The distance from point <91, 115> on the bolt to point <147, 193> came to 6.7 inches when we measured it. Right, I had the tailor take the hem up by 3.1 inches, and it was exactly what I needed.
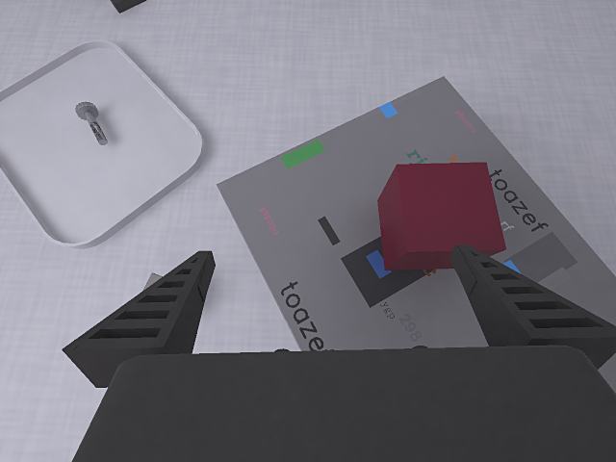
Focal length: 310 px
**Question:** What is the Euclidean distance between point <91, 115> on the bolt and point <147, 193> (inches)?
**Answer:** 6.7 inches

